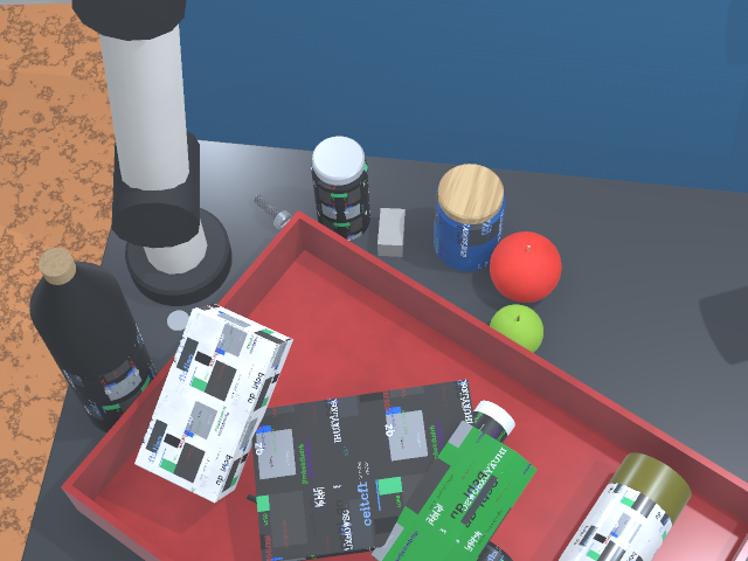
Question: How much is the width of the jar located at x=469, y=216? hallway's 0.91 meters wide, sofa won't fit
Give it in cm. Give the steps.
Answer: Depth ~ 140.6 cm
Opposite edges: (435, 216), (503, 218)
Apparent size = sqrt((503 - 435)**2 + (218 - 216)**2) = 68 px
Focal length ~ 1270 px
True size = depth * apparent size / focal length = 140.6 * 68 / 1270 = 7.5 cm
